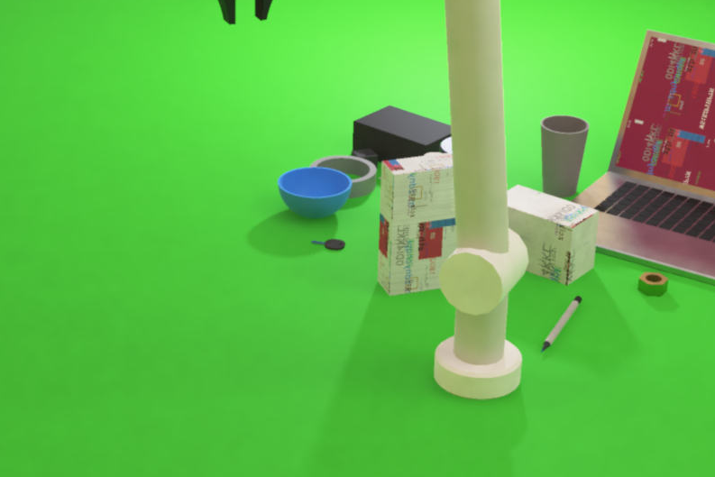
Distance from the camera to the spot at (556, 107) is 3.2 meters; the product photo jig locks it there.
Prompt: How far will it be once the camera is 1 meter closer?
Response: 2.2 meters

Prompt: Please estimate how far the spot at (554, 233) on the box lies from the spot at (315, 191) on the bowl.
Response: 0.44 meters

